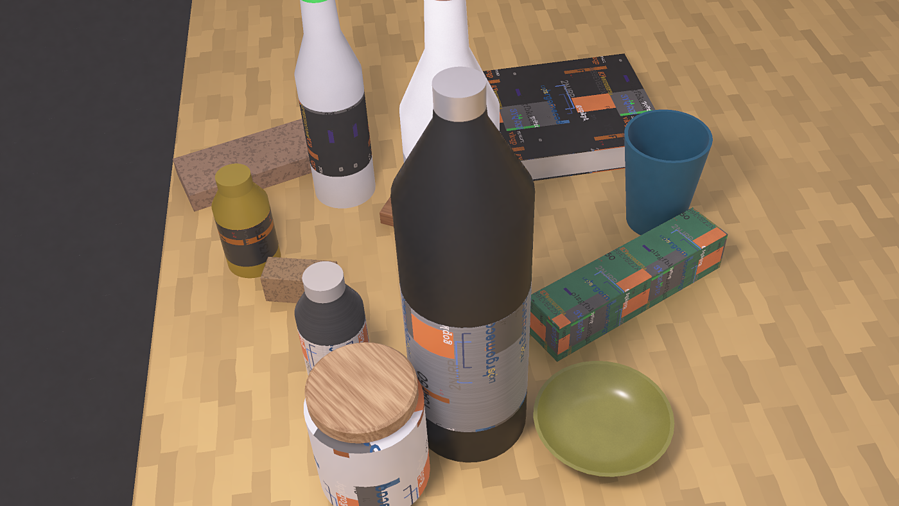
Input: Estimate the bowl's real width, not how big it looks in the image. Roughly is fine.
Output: 10 centimeters.
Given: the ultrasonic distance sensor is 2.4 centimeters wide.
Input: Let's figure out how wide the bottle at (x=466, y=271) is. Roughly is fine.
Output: 8 centimeters.
